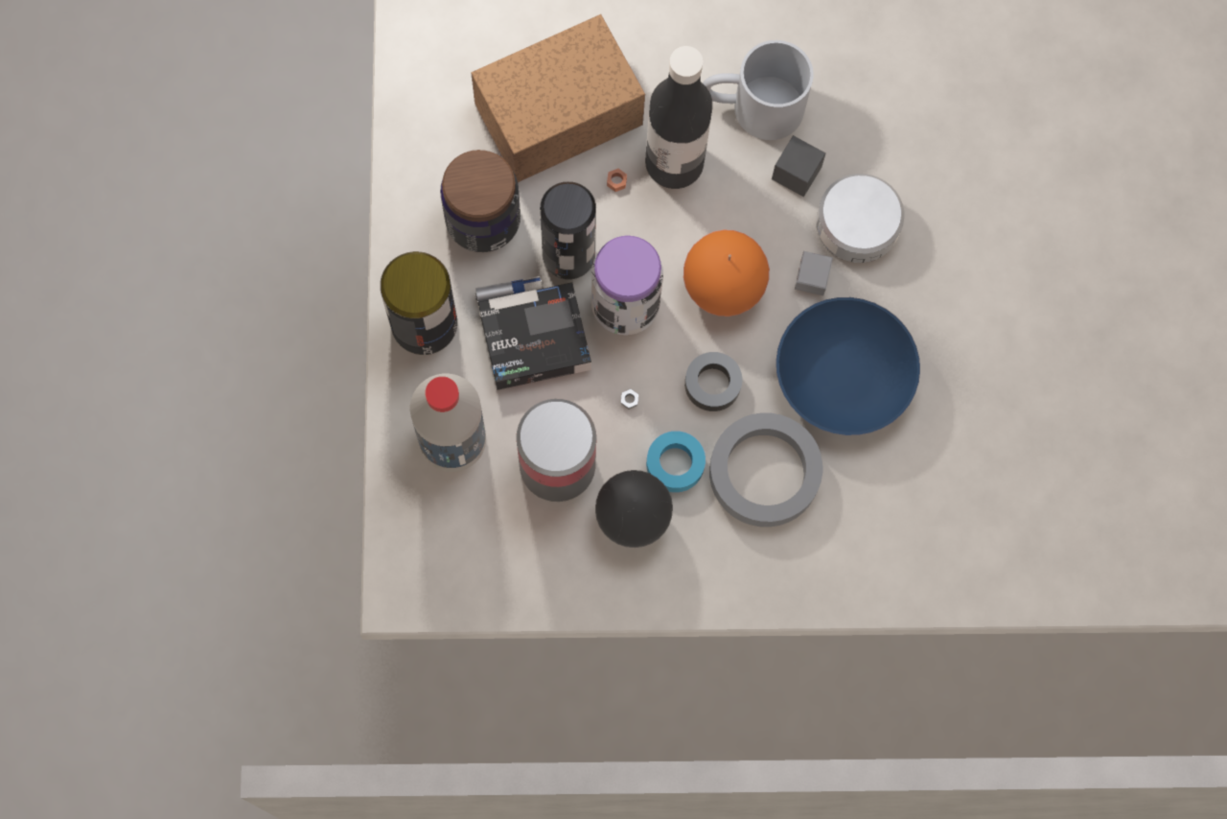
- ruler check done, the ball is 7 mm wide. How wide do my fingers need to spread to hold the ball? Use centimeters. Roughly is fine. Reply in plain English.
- About 7 centimeters, going by the photo. Is 7 mm a typo?
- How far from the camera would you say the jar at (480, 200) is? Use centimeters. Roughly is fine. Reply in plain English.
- It's about 192 centimeters away.
